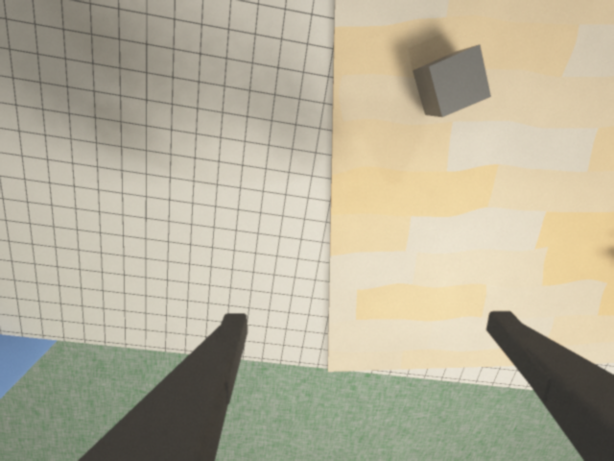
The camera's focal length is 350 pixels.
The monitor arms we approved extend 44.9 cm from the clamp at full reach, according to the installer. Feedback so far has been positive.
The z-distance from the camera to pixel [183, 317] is 23.6 cm.
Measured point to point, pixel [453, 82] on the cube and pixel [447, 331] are 16.3 cm apart.
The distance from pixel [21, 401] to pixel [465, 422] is 167.8 cm.
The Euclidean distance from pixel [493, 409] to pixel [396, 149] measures 155 cm.
